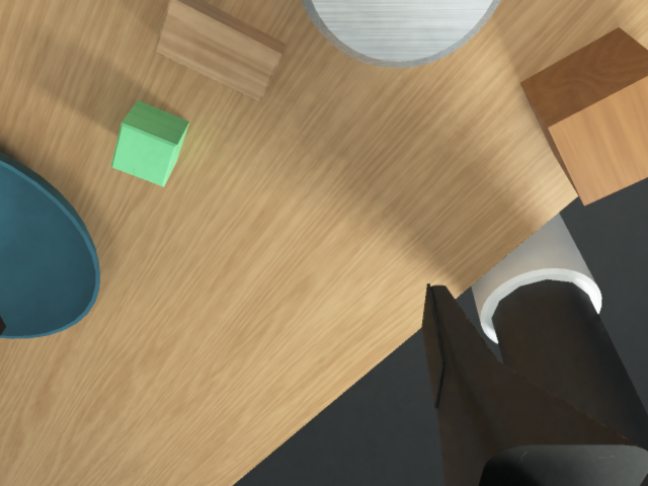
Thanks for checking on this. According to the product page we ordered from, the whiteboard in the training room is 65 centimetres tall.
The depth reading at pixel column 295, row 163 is 35 centimetres.
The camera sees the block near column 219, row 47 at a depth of 28 centimetres.
